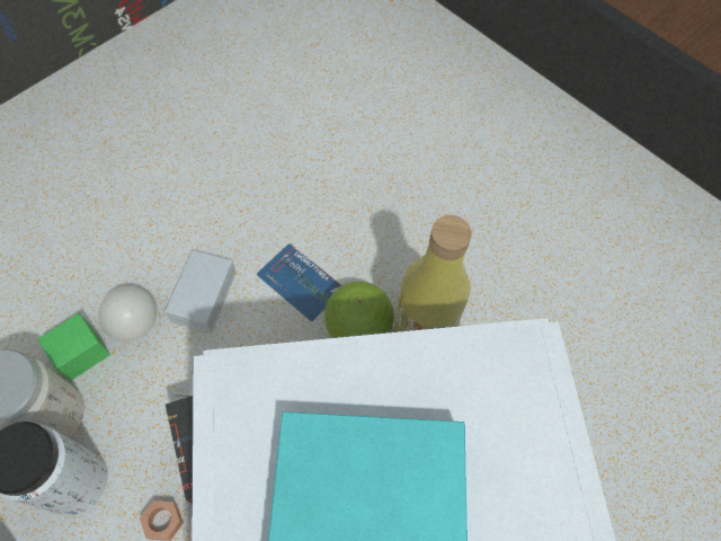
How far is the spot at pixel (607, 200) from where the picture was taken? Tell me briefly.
The camera is 778 millimetres from the spot at pixel (607, 200).
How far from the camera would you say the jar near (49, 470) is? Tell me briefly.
Approximately 506 millimetres.
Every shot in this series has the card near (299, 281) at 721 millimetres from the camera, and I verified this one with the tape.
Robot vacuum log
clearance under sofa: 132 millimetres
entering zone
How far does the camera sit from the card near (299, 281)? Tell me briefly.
Depth: 721 millimetres.
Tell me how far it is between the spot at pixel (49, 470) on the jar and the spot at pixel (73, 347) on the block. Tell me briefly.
It comes to 161 millimetres.
